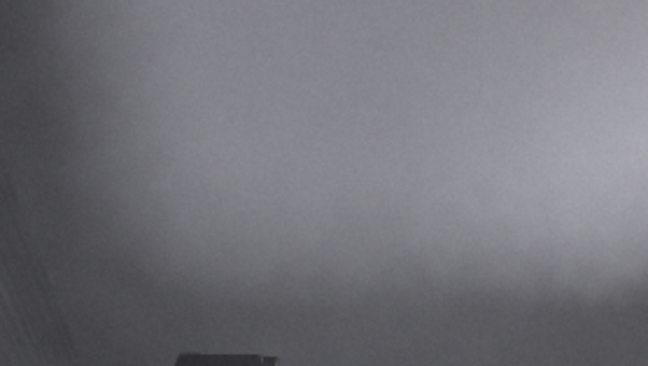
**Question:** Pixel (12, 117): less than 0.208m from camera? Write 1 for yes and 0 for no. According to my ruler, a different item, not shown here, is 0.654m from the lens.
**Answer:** 1

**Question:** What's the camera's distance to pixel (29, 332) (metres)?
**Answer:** 0.174m

